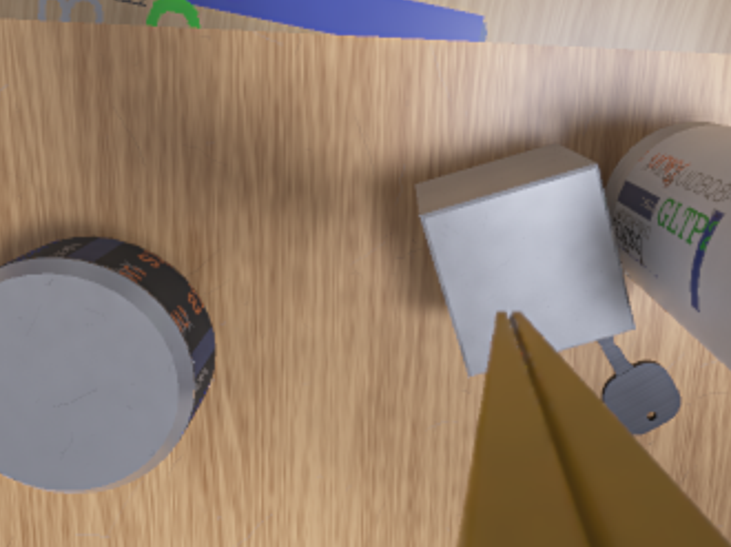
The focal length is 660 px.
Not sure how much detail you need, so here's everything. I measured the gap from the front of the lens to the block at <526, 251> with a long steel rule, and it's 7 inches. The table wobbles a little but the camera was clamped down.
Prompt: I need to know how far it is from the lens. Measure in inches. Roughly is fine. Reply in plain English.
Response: That's 7 inches.

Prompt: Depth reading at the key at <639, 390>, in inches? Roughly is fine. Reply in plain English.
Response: It's 9 inches away.

